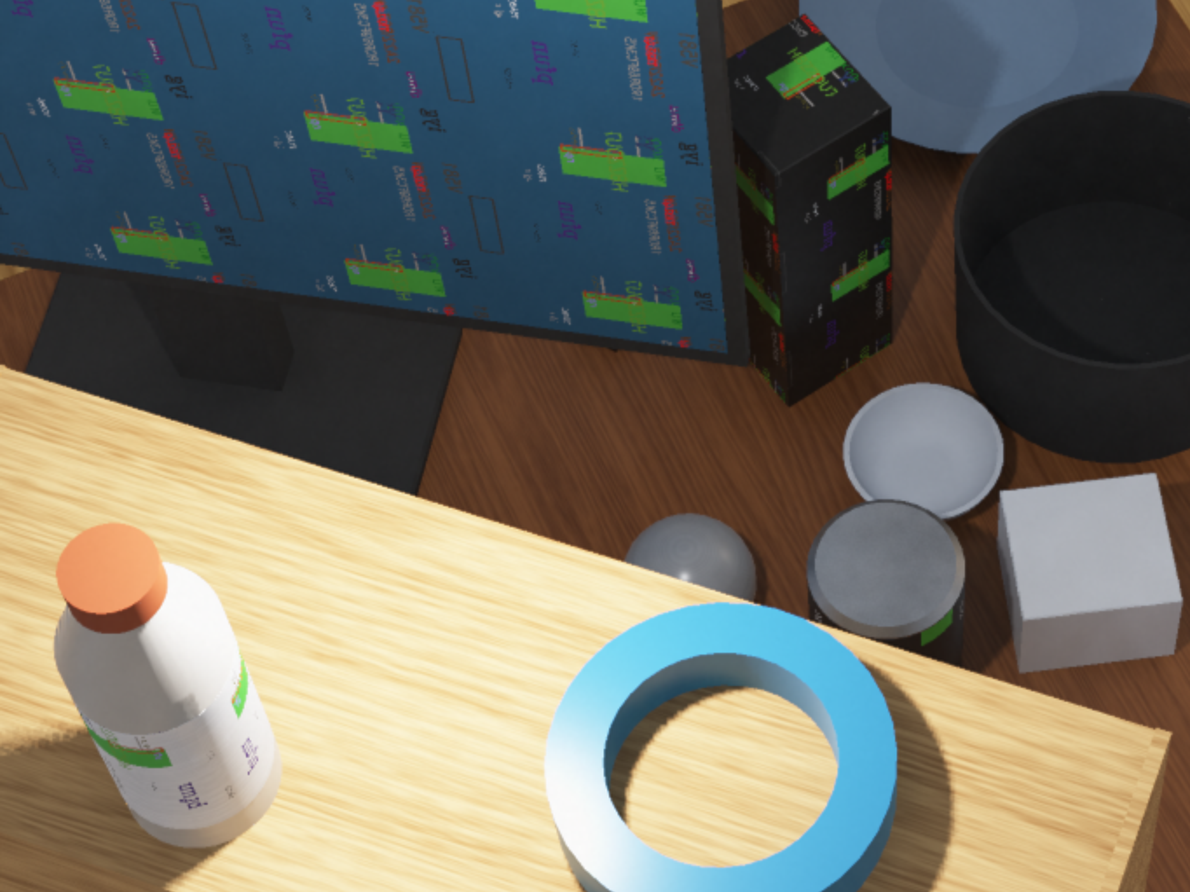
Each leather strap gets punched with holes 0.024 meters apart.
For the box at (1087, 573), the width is 0.08 meters.
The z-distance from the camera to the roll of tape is 1.02 meters.
